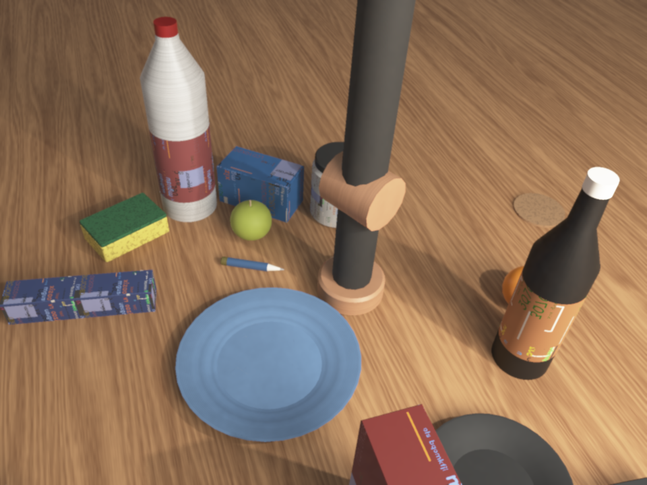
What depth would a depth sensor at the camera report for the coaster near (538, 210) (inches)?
40.1 inches.

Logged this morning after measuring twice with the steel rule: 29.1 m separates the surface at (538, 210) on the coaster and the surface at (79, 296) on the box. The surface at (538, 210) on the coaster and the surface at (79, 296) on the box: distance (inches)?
It looks closer to 29.1 inches, so I'd double-check that 29.1 m.

